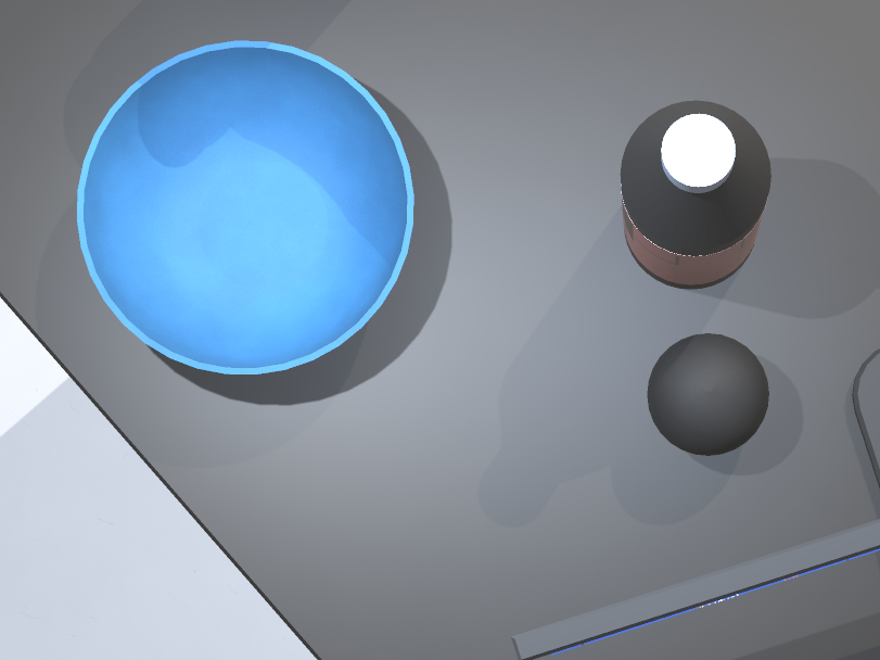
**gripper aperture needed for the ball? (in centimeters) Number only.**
5.5

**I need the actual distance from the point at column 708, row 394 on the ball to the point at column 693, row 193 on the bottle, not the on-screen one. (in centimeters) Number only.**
11.4

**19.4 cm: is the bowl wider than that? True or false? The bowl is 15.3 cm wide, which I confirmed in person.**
false

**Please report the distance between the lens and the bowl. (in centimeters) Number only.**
102

